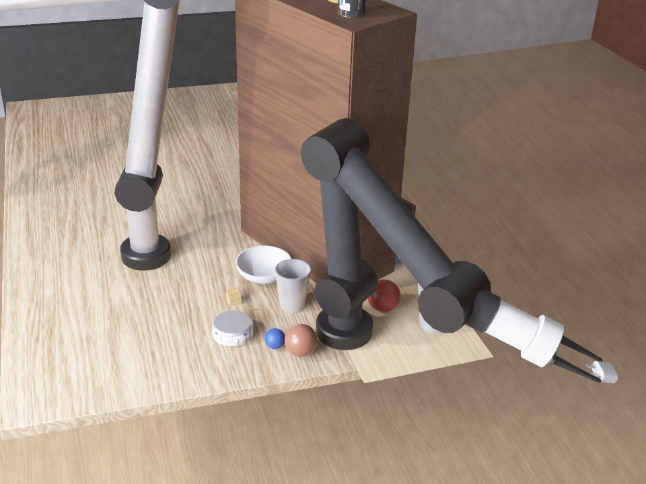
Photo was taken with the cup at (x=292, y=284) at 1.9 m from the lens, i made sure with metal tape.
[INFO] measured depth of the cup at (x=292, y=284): 1.9 m
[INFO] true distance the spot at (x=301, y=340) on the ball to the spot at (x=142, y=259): 0.47 m
